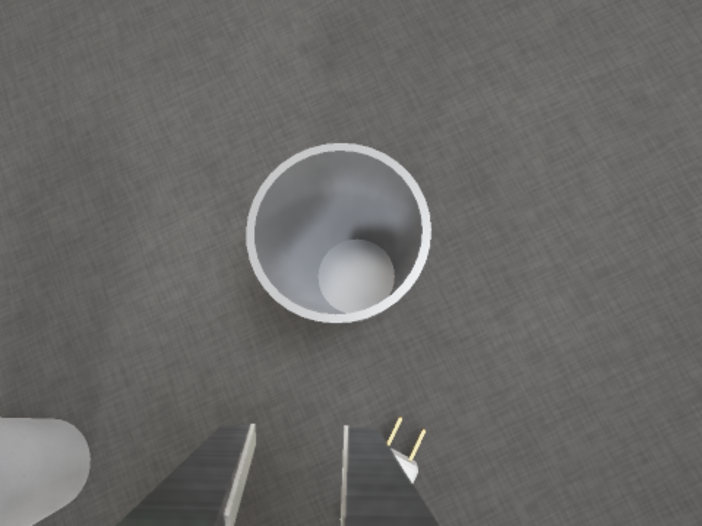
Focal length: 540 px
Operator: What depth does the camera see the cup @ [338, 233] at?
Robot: ~28 cm
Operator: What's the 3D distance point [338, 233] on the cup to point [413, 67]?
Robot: ~11 cm
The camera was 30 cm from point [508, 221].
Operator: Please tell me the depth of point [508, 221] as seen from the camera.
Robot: 30 cm
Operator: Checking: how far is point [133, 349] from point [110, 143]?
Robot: ~13 cm
